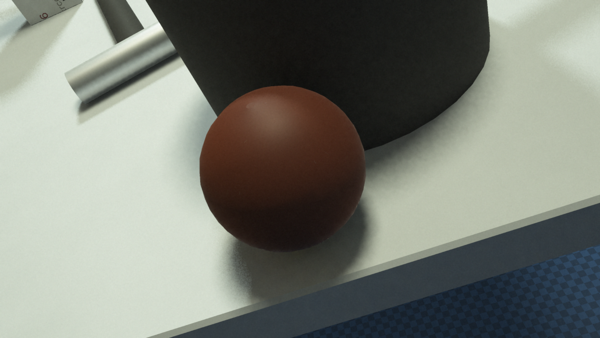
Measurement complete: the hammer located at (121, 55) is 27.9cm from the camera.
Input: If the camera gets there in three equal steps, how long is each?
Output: Going by the figure you gave, it's 9.3cm.
